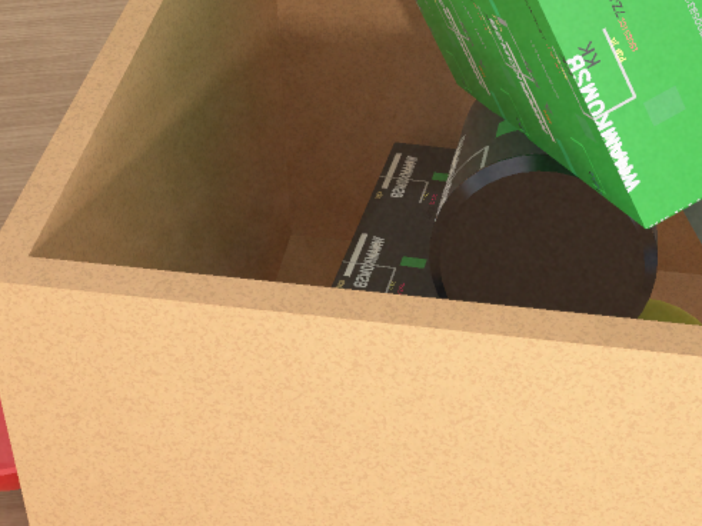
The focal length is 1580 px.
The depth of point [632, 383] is 383 mm.
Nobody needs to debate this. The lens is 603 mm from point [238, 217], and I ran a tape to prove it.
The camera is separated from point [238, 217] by 603 mm.
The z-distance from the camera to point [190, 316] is 372 mm.
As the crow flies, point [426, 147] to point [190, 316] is 289 mm.
